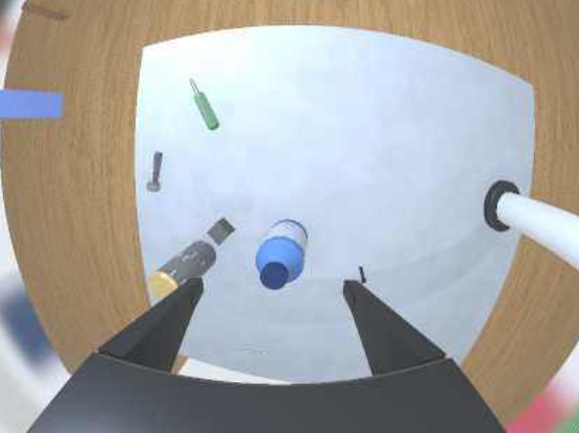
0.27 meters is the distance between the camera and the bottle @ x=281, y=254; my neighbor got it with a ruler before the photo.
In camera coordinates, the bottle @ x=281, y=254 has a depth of 0.27 meters.
